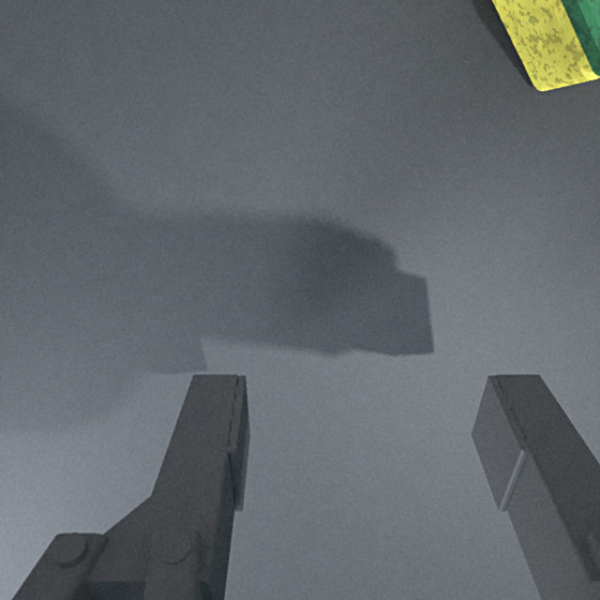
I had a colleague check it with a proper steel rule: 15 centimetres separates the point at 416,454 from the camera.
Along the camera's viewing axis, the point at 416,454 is 15 centimetres out.
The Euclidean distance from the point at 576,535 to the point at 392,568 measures 9 centimetres.
